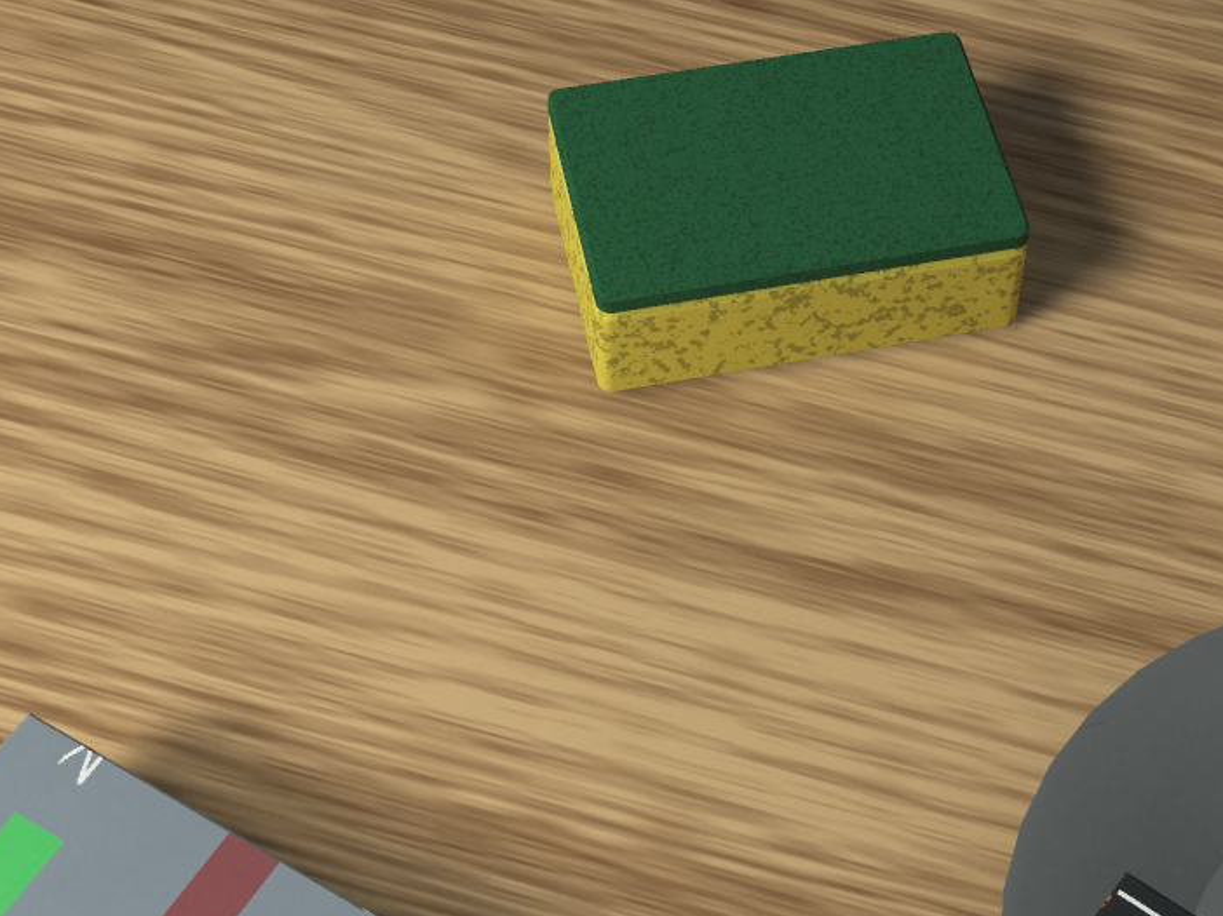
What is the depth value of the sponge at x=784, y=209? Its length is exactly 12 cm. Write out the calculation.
Real size ≈ 12.0 cm (from the question)
Endpoints: (565, 243), (1007, 170)
Size in the image = √((1007 − 565)² + (243 − 170)²) = 448 px
Focal length ≈ 2910 px
Distance = focal length × real size ÷ size in the image = 2910 × 12.0 ÷ 448 = 77.9 cm
